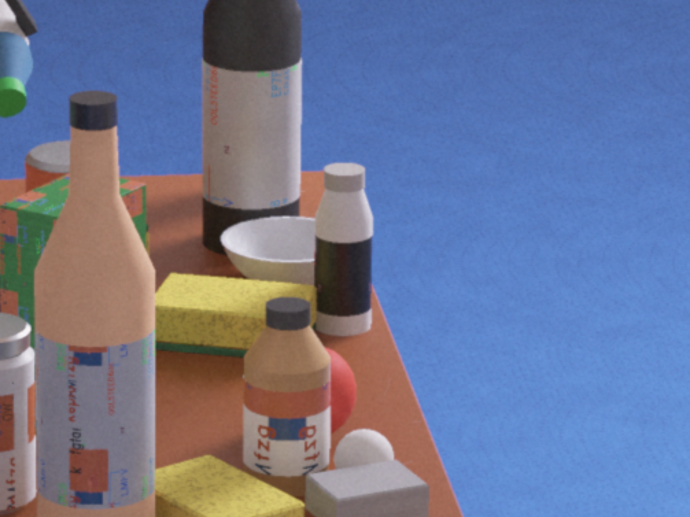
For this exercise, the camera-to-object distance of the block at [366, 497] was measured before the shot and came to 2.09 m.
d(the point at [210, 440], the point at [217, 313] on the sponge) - 0.13 m
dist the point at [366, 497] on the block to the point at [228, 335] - 0.26 m
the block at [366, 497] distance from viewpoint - 2.09 m
